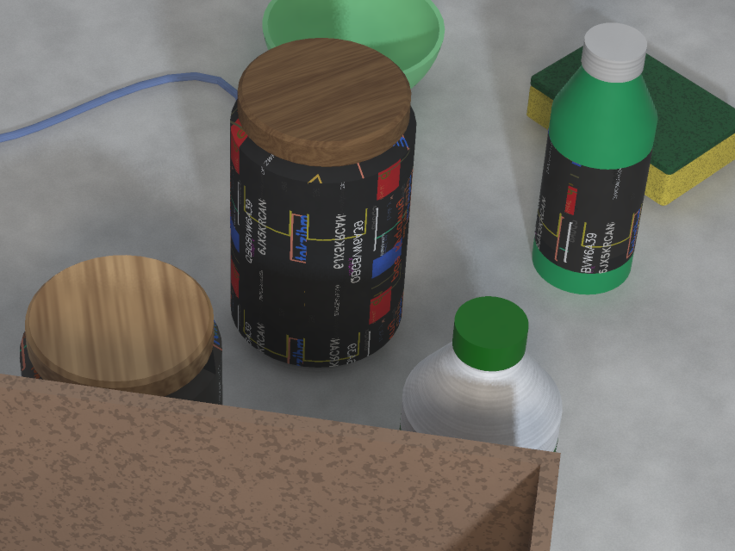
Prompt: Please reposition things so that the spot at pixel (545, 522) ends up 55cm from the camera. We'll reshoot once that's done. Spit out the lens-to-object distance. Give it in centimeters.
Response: Around 74.9 cm.

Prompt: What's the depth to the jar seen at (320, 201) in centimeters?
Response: It's about 95.1 cm away.

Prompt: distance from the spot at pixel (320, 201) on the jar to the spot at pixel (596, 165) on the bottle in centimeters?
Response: They're about 15.1 cm apart.

